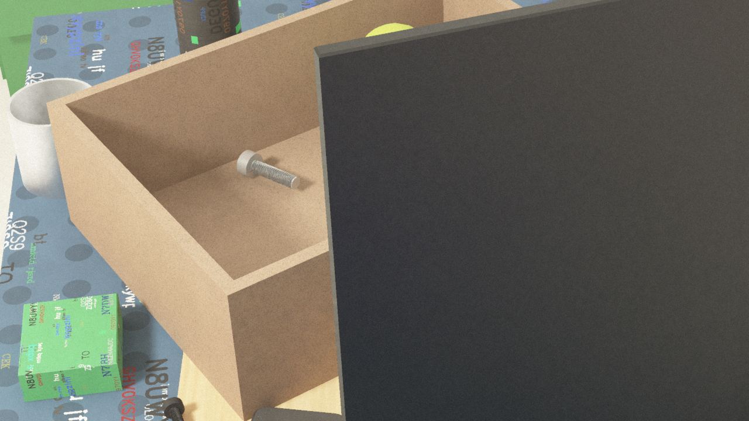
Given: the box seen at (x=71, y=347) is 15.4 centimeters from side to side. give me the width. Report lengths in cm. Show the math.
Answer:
Actual span = 15.4 cm (given)
Answer: 15.4 cm
